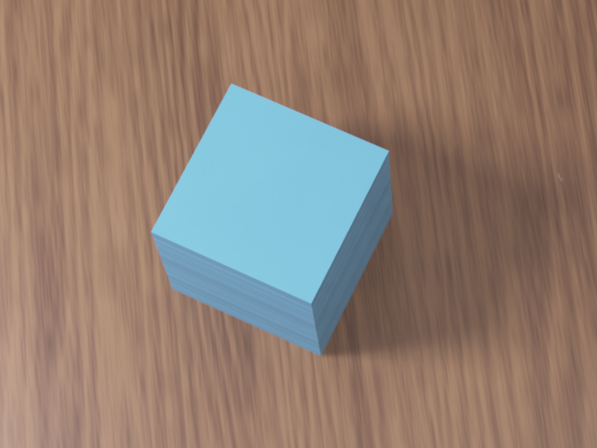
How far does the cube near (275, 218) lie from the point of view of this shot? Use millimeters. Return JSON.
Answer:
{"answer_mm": 585}
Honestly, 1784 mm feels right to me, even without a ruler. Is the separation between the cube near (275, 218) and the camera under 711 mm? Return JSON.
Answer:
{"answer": true}
